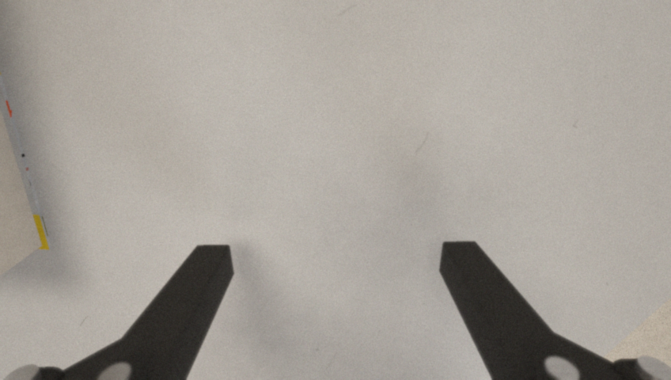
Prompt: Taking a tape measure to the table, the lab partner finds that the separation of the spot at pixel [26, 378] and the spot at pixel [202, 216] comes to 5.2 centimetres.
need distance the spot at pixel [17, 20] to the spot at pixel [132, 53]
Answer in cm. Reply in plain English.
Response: Straight line: 2.4 centimetres.

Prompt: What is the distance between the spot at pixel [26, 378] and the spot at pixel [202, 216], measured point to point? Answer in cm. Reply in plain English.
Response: It's 5.2 centimetres.

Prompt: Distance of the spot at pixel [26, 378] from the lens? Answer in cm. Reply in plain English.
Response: 4.6 centimetres.

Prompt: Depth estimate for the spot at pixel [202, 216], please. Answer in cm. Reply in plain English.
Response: That's 9.4 centimetres.

